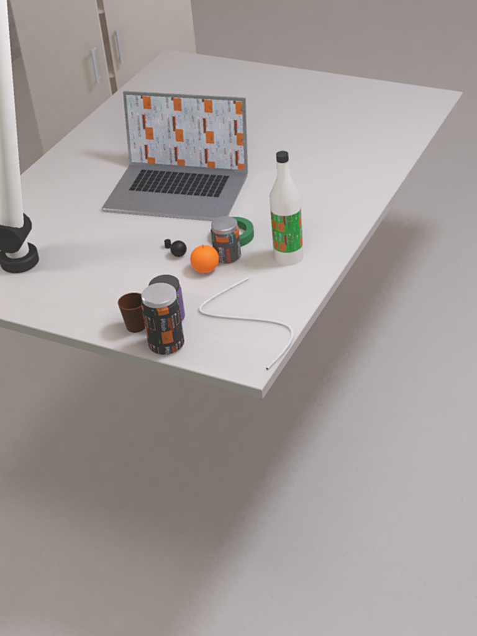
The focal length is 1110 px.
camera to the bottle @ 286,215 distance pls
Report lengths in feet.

8.9 ft

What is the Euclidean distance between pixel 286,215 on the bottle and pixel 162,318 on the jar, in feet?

1.4 ft

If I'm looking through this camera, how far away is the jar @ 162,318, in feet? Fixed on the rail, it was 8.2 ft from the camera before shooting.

8.2 ft

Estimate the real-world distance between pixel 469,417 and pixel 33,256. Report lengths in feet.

4.6 ft

